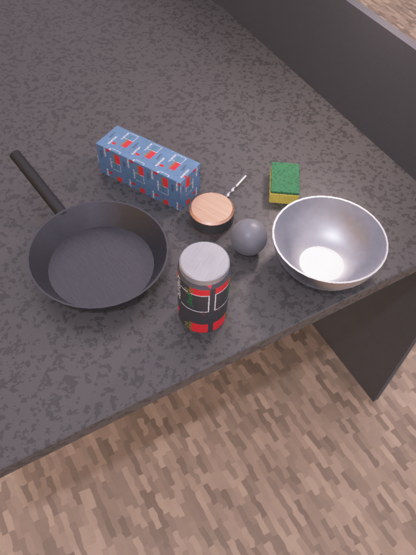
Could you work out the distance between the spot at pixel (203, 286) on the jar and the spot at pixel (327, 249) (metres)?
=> 0.319
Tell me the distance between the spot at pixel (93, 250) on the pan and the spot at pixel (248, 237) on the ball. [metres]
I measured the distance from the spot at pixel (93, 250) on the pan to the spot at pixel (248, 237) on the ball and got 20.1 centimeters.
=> 0.201
